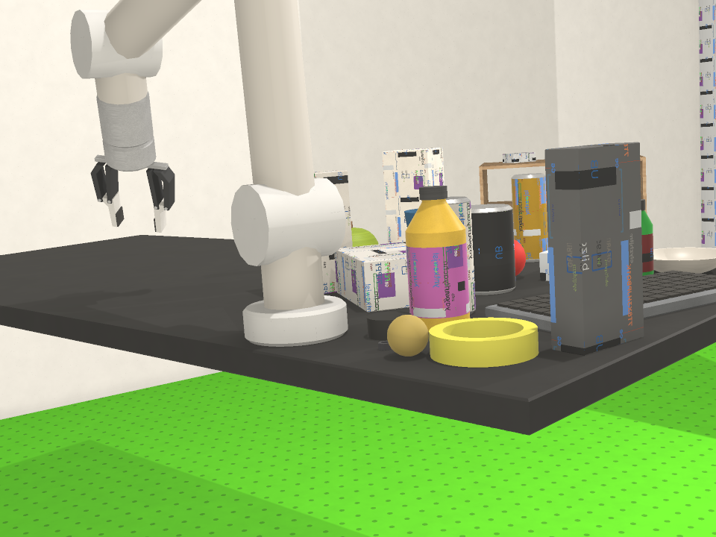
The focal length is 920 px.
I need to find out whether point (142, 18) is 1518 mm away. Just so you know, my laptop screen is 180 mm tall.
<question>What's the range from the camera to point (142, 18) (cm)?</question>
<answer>110.2 cm</answer>
